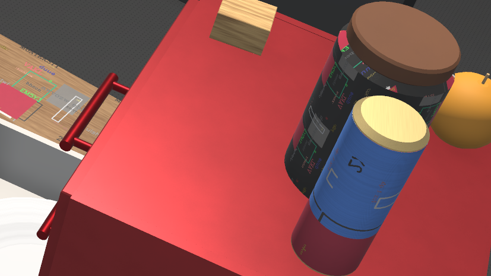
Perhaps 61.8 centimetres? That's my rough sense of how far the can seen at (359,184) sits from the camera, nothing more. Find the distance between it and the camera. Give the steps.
Real size ≈ 5.1 cm
Edges: (323, 169), (393, 203)
Size in the image = √((393 − 323)² + (203 − 169)²) = 78 px
Focal length ≈ 1060 px
Distance = focal length × real size ÷ size in the image = 1060 × 5.1 ÷ 78 = 69.3 cm
